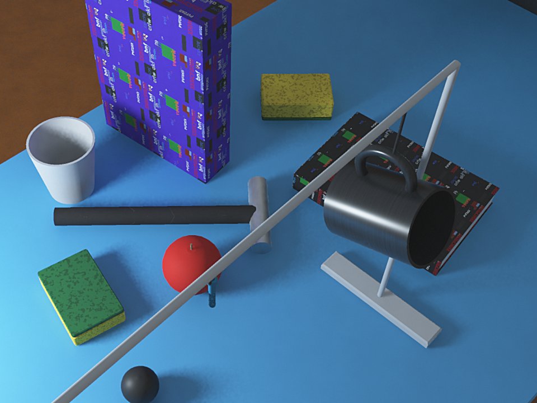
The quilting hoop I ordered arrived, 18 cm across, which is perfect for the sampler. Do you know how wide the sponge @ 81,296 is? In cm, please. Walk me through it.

Depth ≈ 87.4 cm
Endpoints: (55, 310), (107, 282)
Apparent span = √((107 − 55)² + (310 − 282)²) = 59 px
Focal length ≈ 730 px
True span = depth × apparent span ÷ focal length = 87.4 × 59 ÷ 730 = 7.1 cm
